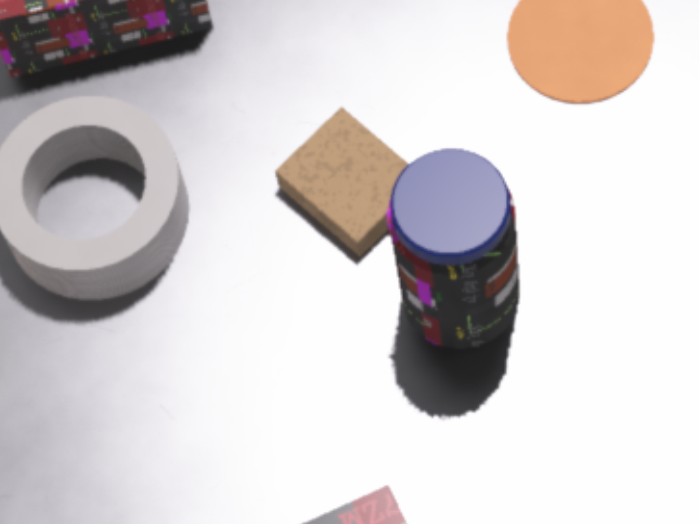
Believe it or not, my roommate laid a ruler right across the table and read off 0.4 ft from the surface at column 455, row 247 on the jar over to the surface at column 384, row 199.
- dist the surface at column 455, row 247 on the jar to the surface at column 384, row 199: 0.4 ft
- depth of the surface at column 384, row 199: 4.1 ft
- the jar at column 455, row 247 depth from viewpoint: 3.8 ft
